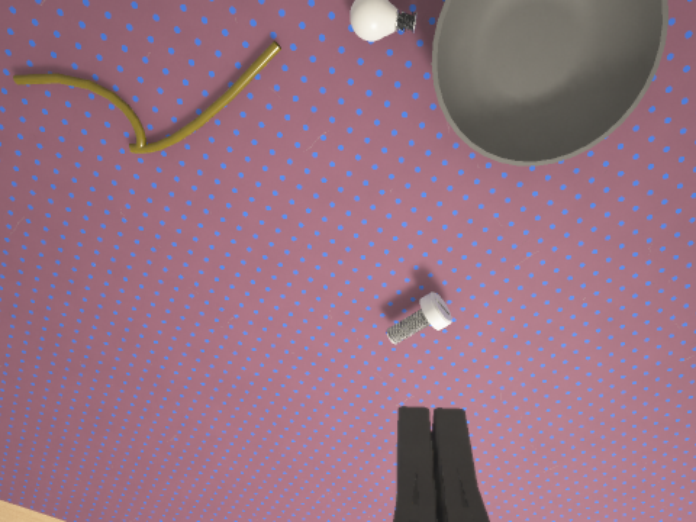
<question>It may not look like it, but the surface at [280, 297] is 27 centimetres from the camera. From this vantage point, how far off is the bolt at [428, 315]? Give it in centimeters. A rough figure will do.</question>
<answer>24 centimetres.</answer>
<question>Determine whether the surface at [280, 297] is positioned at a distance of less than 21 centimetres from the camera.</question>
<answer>No.</answer>
